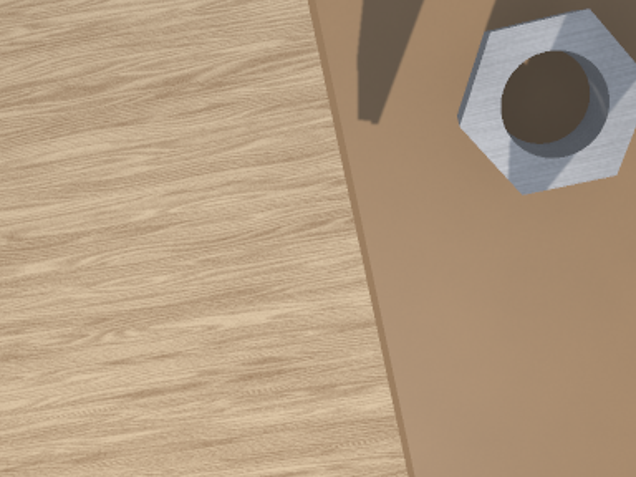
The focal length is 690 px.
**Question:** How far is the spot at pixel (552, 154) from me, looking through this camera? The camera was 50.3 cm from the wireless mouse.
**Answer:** 13.1 cm

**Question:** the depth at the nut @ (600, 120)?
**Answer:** 12.8 cm

